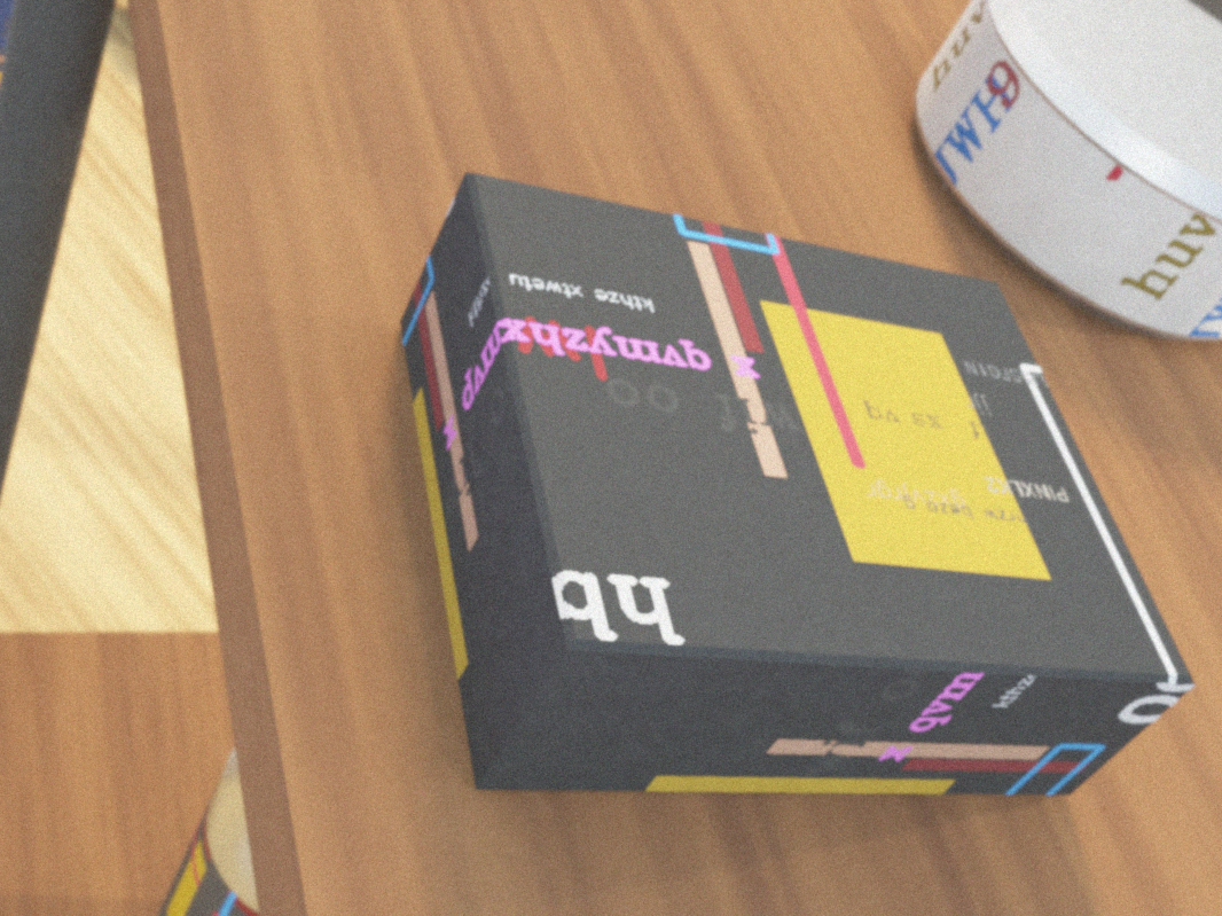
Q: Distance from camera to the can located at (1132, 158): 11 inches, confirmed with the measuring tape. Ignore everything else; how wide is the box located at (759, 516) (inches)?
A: Around 3.5 inches
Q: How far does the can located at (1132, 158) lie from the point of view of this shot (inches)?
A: 11 inches
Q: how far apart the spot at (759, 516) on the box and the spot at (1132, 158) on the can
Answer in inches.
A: Around 5.3 inches
